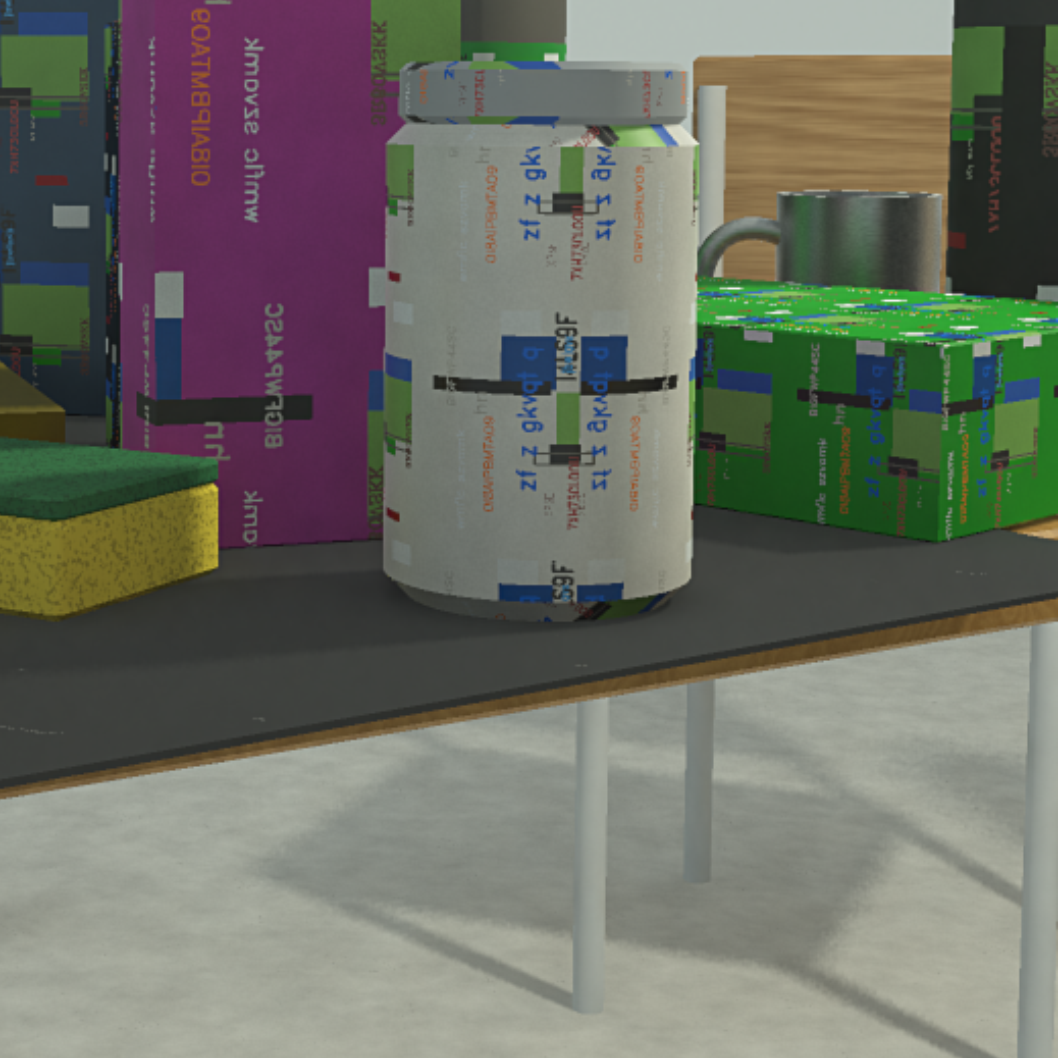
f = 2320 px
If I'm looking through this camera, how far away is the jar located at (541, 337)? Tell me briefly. Looks like 54.5 cm.
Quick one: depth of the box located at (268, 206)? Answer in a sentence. The box located at (268, 206) sits about 64 cm away.
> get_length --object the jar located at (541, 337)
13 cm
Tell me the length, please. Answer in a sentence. I'll go with the given 13 cm.
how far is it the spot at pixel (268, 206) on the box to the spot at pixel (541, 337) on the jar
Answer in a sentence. It comes to 11.7 cm.
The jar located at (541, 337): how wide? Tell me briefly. 7.3 cm
